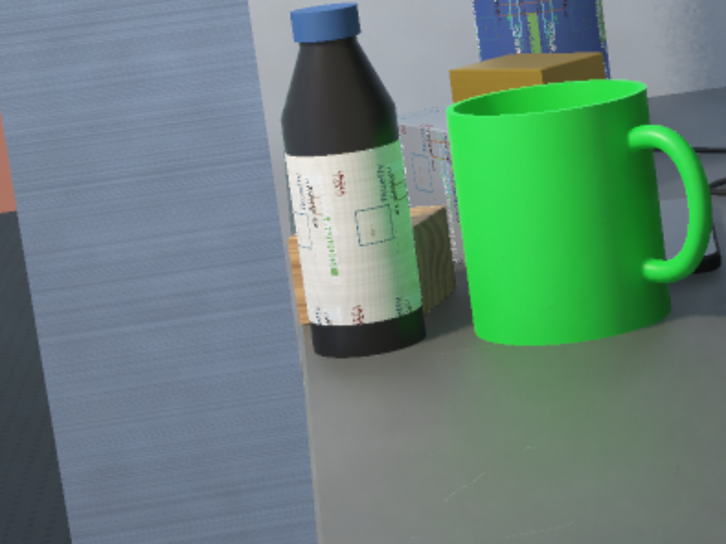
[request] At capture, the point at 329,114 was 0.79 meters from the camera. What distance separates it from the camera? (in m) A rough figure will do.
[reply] 0.79 meters
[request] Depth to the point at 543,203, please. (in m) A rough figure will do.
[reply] 0.77 meters
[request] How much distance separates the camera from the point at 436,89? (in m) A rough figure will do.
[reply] 1.31 meters
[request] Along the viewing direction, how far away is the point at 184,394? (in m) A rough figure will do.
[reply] 2.16 meters
